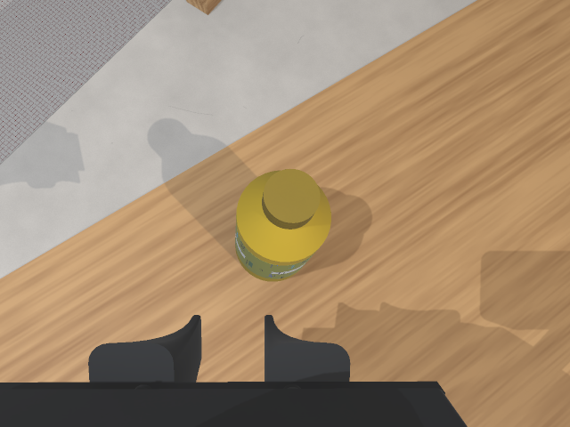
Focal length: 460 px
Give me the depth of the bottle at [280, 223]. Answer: About 243 millimeters.
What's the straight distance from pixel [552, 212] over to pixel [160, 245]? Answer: ~319 millimeters
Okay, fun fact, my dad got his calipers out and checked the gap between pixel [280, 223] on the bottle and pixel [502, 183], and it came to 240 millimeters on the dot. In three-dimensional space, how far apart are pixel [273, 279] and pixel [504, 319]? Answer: 181 millimeters
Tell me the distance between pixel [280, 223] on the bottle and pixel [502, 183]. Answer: Using the given value, 240 millimeters.
